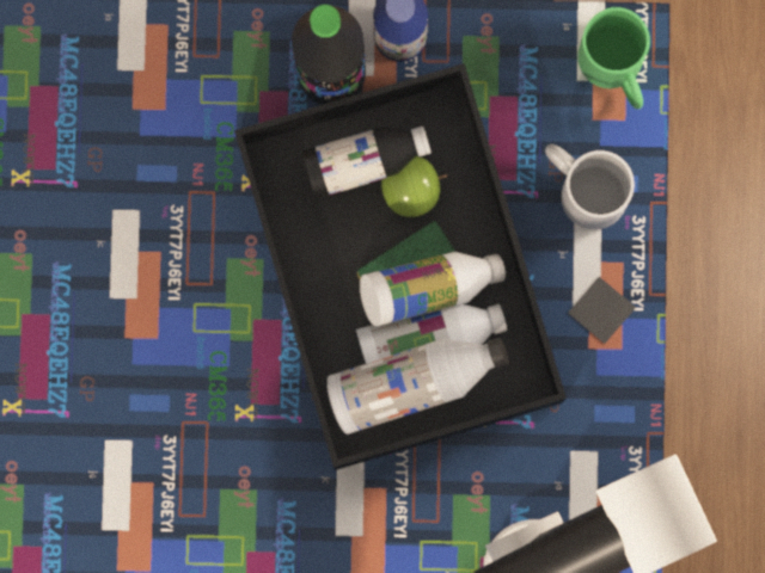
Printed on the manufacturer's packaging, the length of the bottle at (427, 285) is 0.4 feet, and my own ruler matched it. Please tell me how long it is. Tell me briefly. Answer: 0.4 feet end to end.
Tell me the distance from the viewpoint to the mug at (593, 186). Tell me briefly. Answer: The depth is 8.5 feet.
